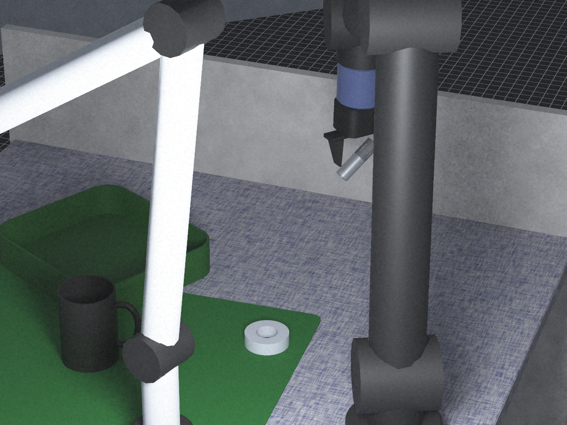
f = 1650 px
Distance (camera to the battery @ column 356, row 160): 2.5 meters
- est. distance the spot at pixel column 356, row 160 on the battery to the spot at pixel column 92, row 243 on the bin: 0.5 meters
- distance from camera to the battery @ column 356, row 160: 2.5 meters
